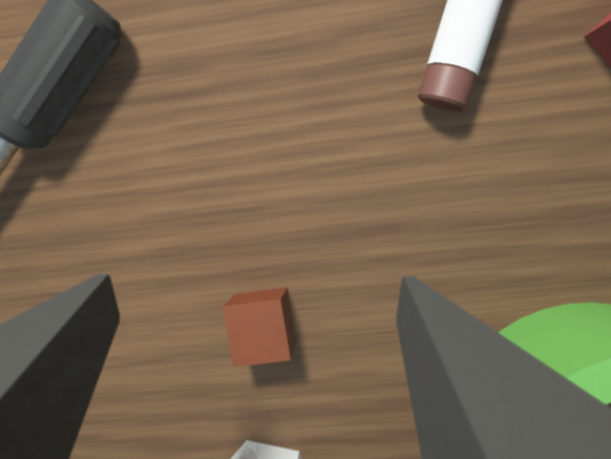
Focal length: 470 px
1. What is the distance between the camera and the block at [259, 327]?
approximately 16.9 cm
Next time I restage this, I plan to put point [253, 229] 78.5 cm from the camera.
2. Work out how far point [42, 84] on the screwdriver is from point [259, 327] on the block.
approximately 11.3 cm
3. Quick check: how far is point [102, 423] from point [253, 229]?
approximately 10.8 cm
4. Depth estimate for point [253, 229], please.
approximately 18.5 cm
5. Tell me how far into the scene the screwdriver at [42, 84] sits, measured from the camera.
approximately 16.1 cm
